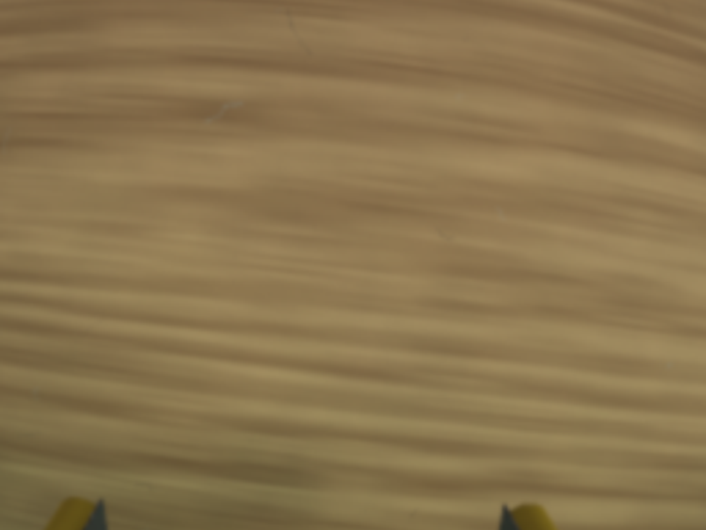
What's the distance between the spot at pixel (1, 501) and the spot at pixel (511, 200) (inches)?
8.3

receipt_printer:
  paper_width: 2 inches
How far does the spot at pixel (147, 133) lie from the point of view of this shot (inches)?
7.9

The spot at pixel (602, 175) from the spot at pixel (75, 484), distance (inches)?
8.3

